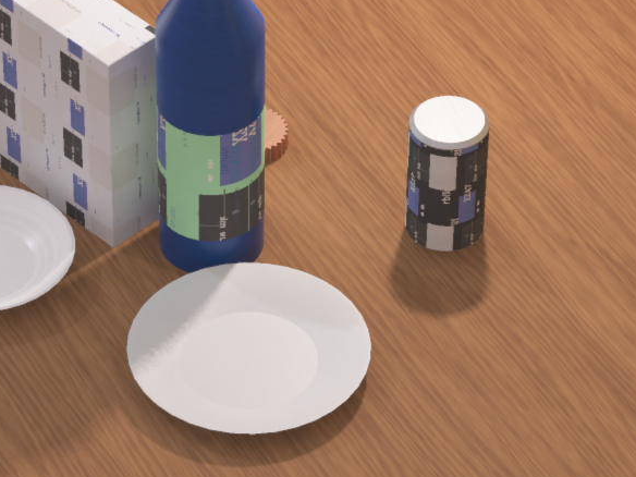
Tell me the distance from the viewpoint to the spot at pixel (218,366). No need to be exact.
3.2 m
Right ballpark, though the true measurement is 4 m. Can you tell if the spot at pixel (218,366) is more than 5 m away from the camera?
no
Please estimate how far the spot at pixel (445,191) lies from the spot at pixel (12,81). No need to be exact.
0.5 m
